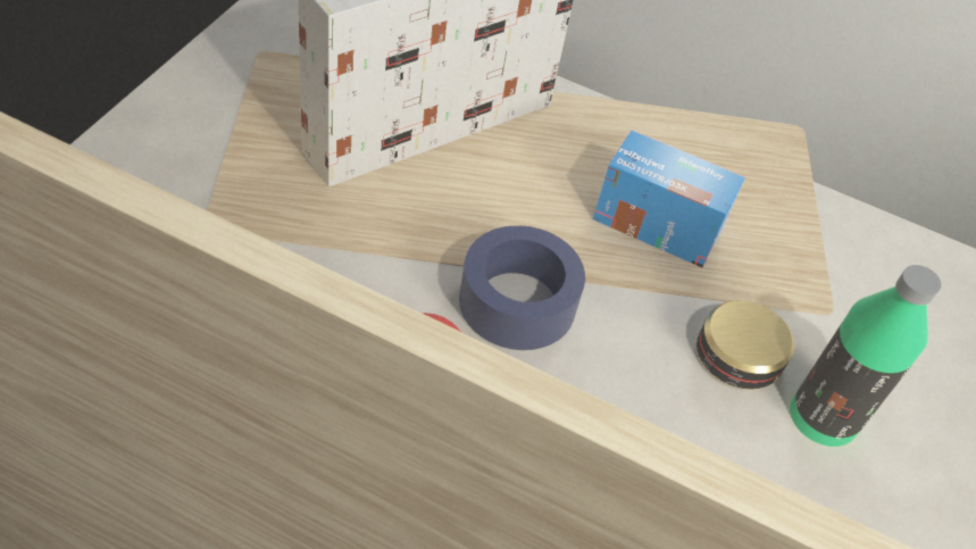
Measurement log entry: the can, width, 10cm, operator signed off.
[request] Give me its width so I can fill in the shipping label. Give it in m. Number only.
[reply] 0.1
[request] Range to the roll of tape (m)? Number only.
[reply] 1.203
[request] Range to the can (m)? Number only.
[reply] 1.142
